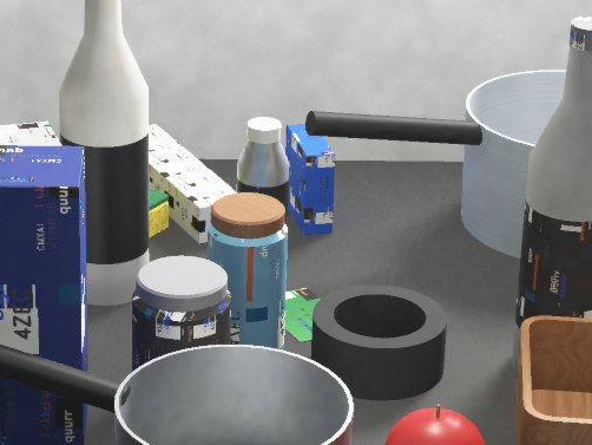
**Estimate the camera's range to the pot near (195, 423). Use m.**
1.56

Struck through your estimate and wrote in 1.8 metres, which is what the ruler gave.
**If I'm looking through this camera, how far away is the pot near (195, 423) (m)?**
1.8

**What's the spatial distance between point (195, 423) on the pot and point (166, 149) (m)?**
0.58

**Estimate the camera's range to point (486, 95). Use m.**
2.29

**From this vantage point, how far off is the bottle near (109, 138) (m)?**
1.99

